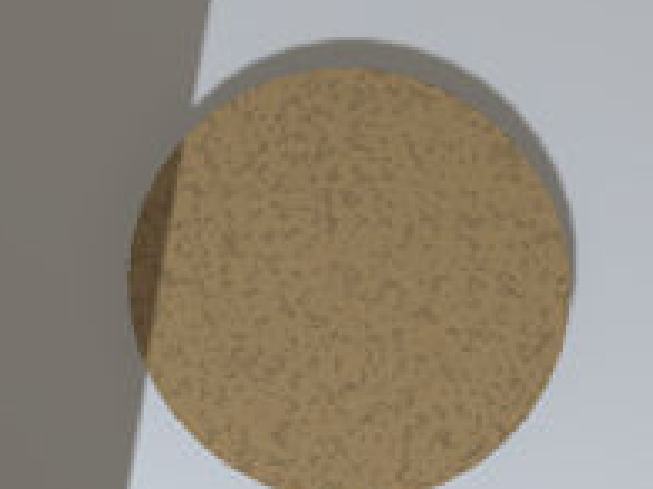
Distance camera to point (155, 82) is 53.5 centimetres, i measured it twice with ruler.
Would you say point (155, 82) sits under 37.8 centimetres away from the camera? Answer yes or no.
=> no
